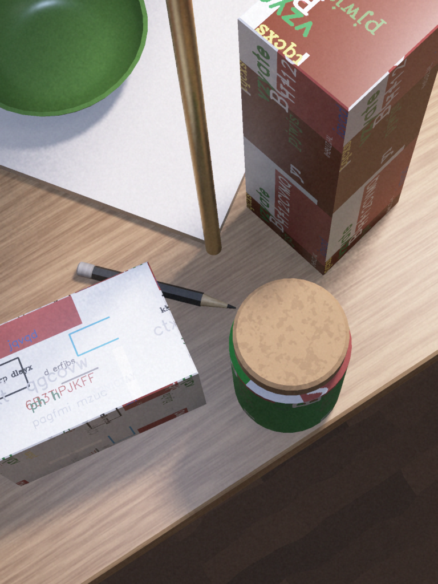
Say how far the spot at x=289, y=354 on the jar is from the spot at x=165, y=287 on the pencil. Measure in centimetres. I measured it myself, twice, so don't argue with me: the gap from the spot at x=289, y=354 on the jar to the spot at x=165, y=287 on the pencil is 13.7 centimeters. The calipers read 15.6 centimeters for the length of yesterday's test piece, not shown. 13.7 centimeters.
